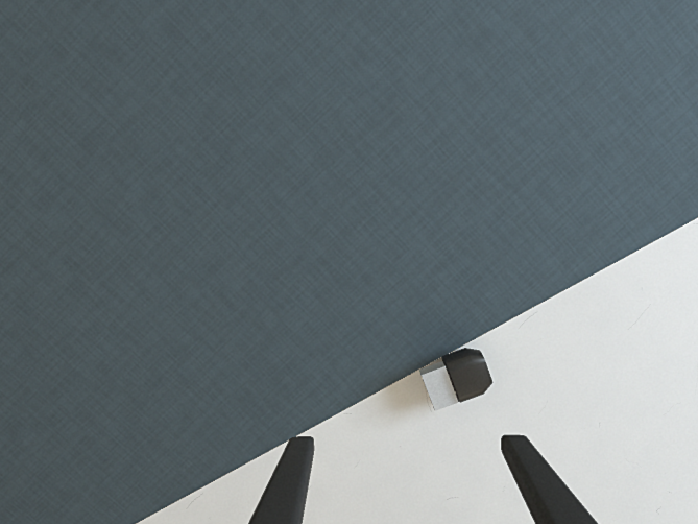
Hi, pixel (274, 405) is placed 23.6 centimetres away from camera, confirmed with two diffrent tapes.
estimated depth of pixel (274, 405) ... 23.6 centimetres
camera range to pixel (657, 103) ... 21.4 centimetres
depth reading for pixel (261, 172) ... 21.9 centimetres
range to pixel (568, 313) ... 22.9 centimetres
